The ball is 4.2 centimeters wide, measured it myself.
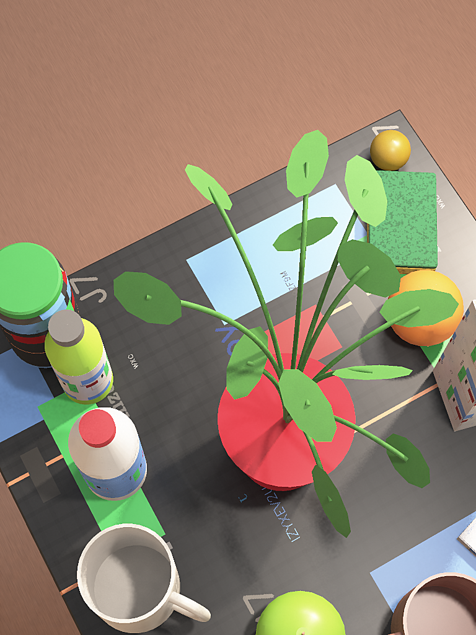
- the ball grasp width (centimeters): 4.2
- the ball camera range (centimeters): 118.9
